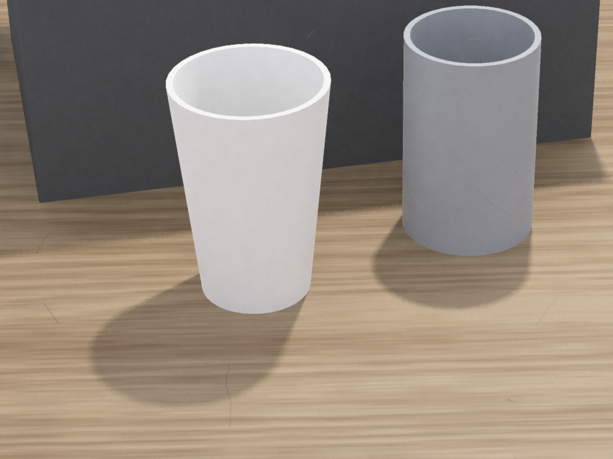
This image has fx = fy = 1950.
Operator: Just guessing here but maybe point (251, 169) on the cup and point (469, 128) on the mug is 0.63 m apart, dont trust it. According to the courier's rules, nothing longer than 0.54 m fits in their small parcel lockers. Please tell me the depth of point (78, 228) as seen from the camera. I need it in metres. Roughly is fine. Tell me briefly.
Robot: 0.99 m from the camera.
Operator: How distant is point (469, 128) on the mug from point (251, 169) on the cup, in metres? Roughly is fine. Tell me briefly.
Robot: Straight line: 0.12 m.
